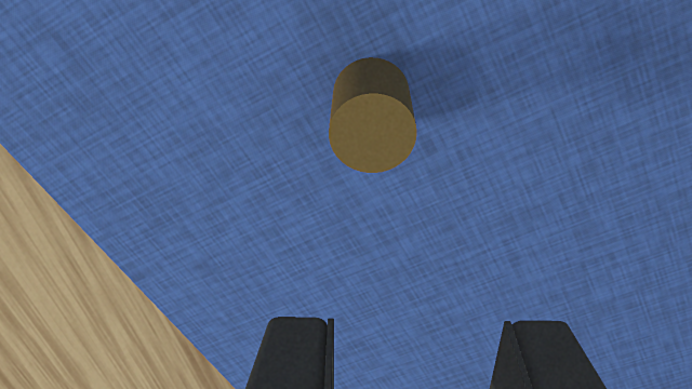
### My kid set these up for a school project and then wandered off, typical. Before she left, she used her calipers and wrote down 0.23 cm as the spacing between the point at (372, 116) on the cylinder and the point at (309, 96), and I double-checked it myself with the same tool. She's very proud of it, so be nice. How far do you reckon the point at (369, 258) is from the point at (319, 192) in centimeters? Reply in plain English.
approx 3.6 cm

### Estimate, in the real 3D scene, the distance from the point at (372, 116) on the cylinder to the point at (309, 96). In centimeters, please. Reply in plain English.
0.23 cm can't be right. It looks like about 3.7 cm.

